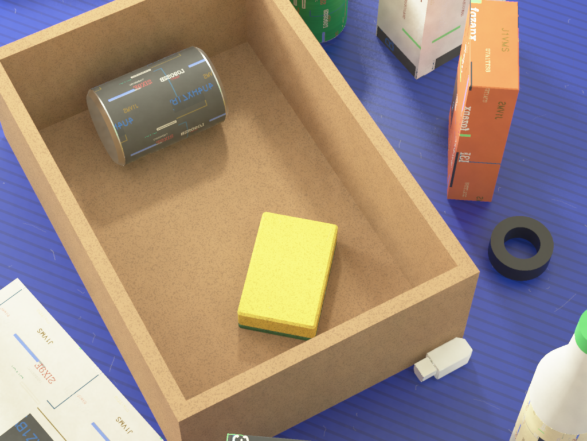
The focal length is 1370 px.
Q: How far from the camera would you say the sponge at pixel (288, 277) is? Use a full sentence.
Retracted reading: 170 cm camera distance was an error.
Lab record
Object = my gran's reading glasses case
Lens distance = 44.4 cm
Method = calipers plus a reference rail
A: In camera coordinates, the sponge at pixel (288, 277) has a depth of 115.7 cm.
